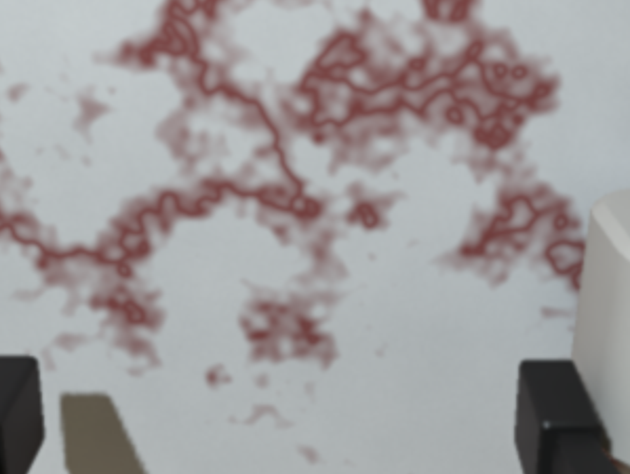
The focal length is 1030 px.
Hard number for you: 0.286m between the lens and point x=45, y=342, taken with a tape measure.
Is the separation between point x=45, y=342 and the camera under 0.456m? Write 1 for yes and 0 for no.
1
